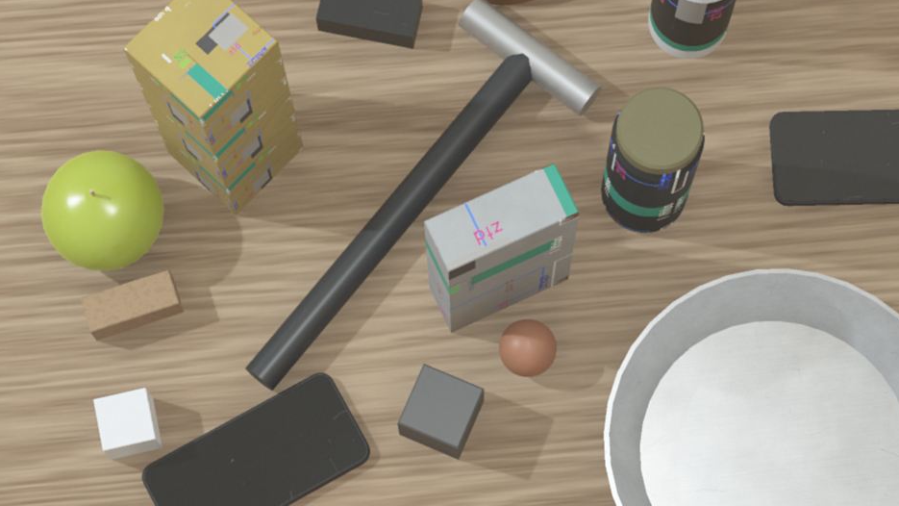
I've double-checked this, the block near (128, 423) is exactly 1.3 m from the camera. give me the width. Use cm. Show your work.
Distance from the camera = 130.0 cm (your figure)
Edge pixels: (99, 430), (156, 417)
Size in the image = sqrt((156 - 99)^2 + (430 - 417)^2) = 58 px
Focal length ≈ 2220 px
Physical size = distance from the camera * size in the image / focal length = 130.0 * 58 / 2220 = 3.4 cm
